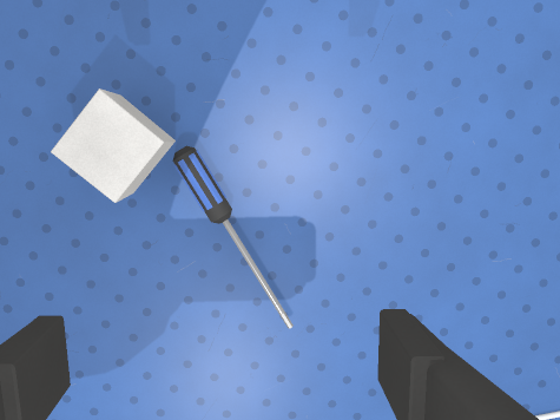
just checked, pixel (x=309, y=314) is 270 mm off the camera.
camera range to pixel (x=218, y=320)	266 mm
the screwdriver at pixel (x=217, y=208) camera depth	241 mm
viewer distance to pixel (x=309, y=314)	270 mm
